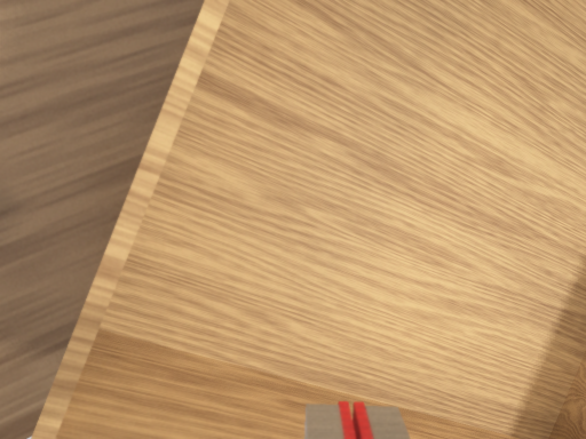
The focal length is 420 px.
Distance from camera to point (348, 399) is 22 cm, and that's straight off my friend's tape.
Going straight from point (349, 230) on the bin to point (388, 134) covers 5.2 cm.
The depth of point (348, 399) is 22 cm.
